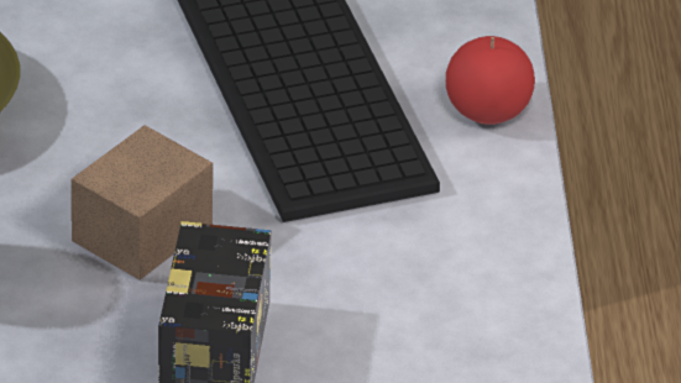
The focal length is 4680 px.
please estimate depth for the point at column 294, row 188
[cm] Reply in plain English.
About 367 centimetres.
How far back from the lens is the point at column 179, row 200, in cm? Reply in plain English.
It's roughly 360 centimetres from the lens.
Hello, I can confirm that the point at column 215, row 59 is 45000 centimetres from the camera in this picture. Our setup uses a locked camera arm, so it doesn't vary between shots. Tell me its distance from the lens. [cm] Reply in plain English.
That 45000 centimetres doesn't fit this picture. I'd estimate 379 centimetres.
